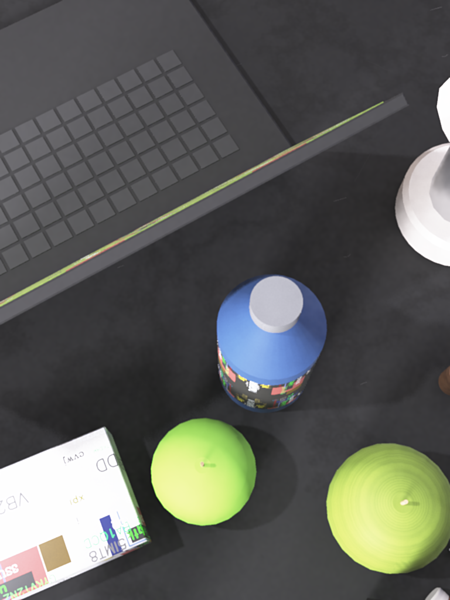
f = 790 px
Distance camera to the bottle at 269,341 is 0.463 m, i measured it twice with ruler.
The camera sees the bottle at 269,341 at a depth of 0.463 m.
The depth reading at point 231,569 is 0.552 m.
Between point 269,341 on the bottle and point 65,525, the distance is 0.192 m.
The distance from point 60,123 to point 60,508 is 0.312 m.
